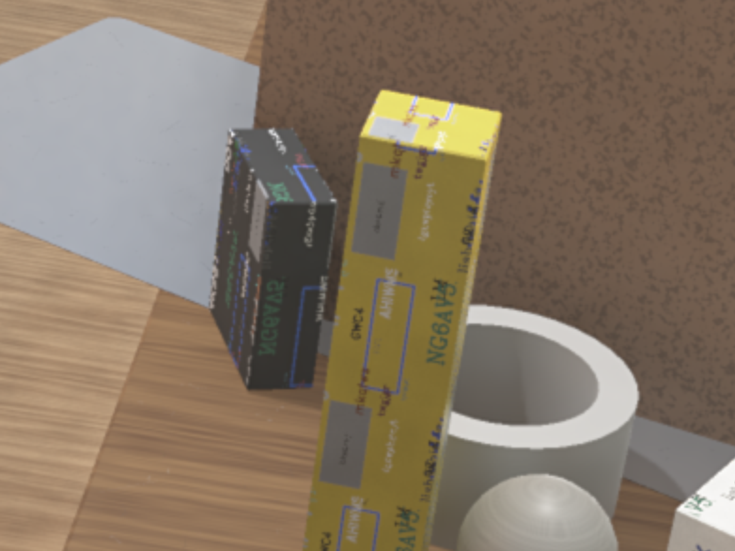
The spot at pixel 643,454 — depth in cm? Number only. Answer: 98.6
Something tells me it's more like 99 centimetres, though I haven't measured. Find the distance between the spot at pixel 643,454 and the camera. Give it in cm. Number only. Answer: 98.6
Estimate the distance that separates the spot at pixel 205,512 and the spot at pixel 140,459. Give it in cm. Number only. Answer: 4.1
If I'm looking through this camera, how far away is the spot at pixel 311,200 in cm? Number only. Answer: 95.7
